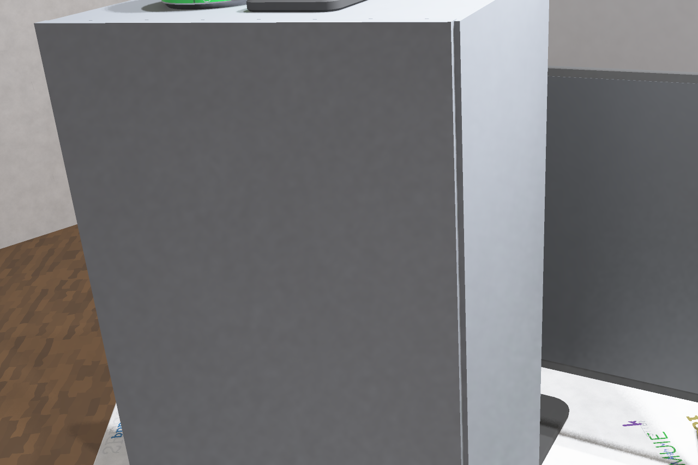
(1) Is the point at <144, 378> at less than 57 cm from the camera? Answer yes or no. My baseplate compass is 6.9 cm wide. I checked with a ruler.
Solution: no
